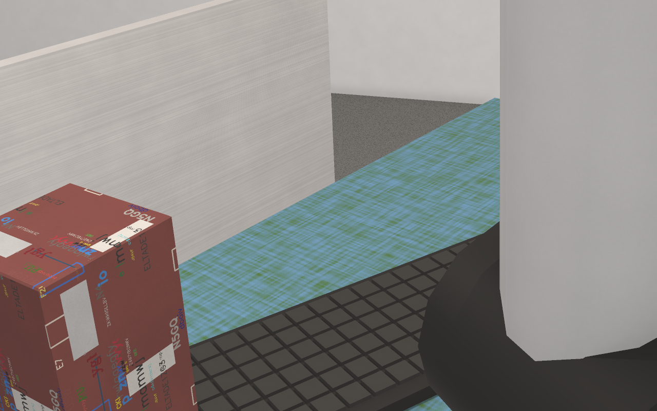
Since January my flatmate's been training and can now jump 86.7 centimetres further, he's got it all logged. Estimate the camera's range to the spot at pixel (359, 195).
The range from the camera to the spot at pixel (359, 195) is 83.5 centimetres.
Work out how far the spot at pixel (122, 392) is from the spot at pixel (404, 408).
From the spot at pixel (122, 392) to the spot at pixel (404, 408) it is 21.8 centimetres.
